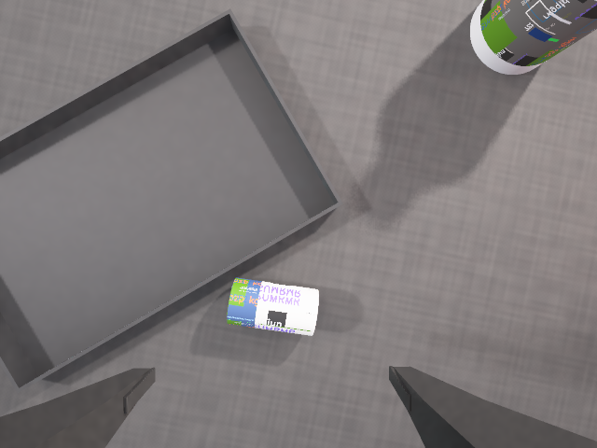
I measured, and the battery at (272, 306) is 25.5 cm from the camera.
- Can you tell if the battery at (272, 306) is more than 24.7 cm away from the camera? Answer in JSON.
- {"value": true}
